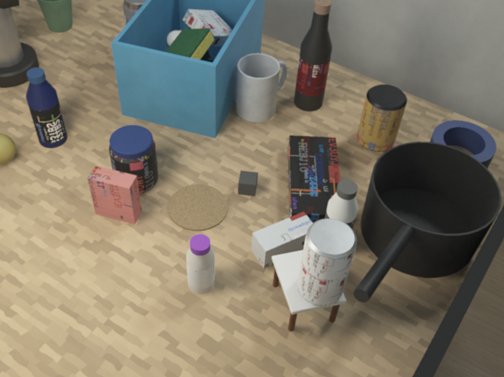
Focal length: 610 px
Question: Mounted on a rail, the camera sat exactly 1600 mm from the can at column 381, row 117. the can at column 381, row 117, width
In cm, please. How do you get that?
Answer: Distance ≈ 160.0 cm, as given
Edge pixels: (361, 113), (400, 122)
Size in the image = √((400 − 361)² + (122 − 113)²) = 40 px
Real size = distance × size in the image / focal length = 160.0 × 40 / 610 = 10.5 cm
